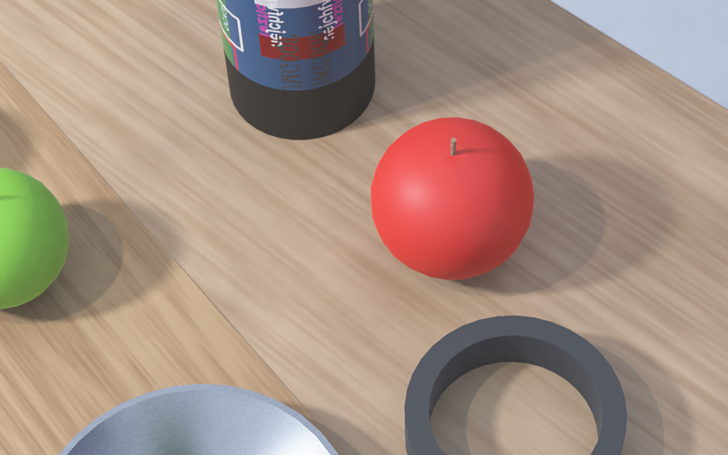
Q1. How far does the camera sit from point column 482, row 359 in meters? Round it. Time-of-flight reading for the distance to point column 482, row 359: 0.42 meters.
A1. 0.42 meters

